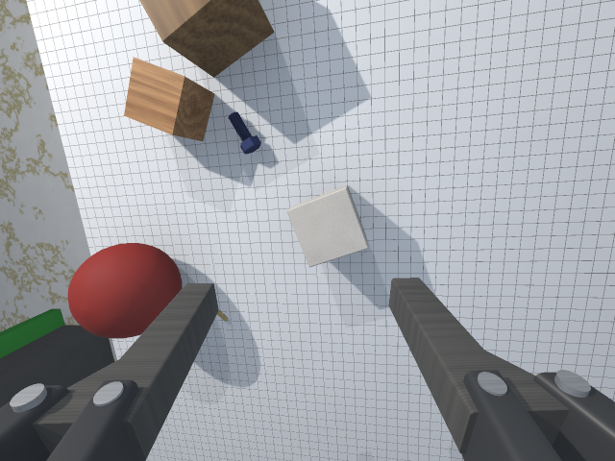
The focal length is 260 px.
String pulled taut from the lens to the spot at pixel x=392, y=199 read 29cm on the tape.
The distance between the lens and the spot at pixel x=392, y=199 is 29cm.
